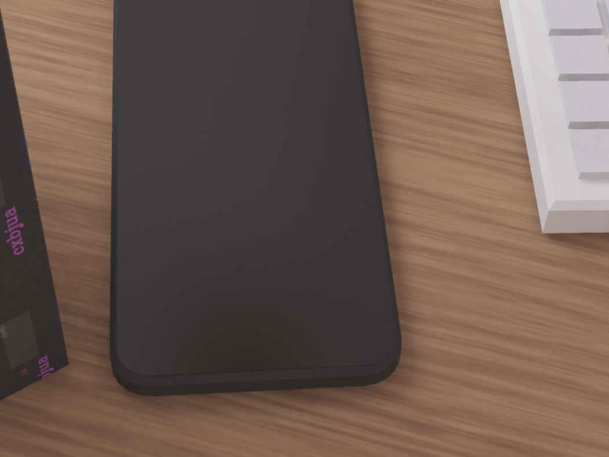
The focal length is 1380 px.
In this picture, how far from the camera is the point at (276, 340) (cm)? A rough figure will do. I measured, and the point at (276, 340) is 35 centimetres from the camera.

35 centimetres

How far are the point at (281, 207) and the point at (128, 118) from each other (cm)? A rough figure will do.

5 centimetres

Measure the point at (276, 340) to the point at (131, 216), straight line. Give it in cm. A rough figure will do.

6 centimetres

